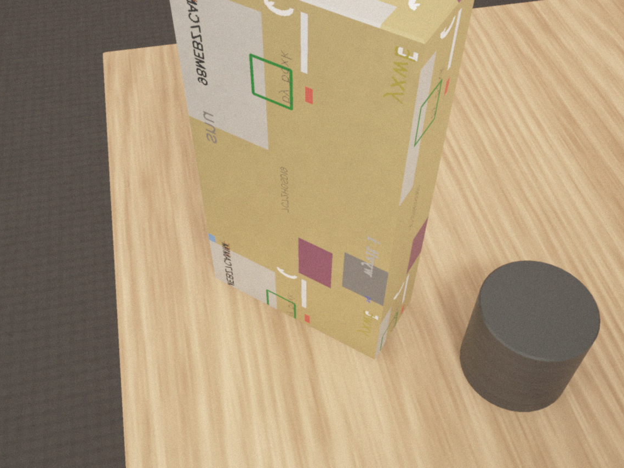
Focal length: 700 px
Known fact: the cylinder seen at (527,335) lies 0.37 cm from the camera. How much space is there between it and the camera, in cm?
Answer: That 0.37 cm doesn't fit this picture. I'd estimate 26.7 cm.
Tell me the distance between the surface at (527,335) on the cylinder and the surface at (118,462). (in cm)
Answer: 91.2 cm
